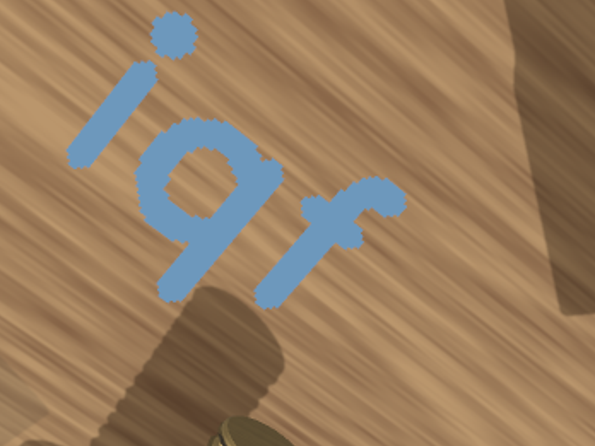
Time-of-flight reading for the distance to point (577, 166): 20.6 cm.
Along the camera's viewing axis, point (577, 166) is 20.6 cm out.
